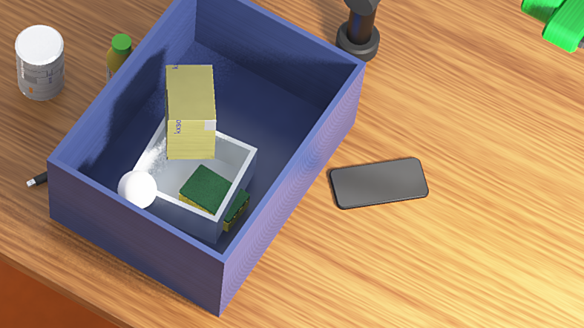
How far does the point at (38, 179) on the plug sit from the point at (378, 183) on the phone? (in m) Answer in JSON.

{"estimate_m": 0.52}

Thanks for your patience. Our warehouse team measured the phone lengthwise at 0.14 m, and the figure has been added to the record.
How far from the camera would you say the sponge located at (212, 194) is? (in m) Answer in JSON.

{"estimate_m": 2.76}

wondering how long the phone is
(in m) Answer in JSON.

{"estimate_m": 0.14}

